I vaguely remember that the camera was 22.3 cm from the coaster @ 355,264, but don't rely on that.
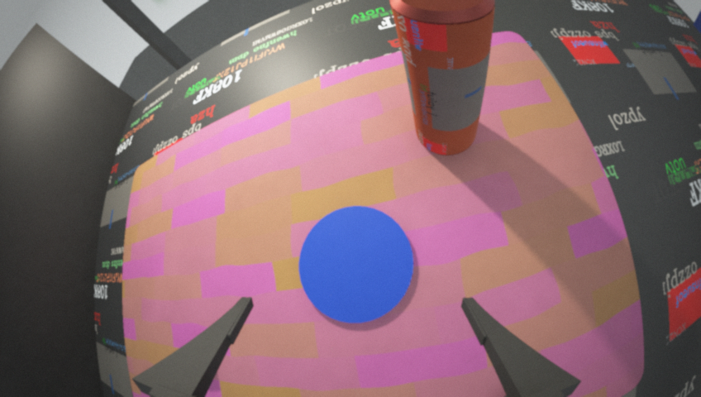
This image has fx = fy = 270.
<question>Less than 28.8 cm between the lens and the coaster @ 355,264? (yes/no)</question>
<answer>yes</answer>
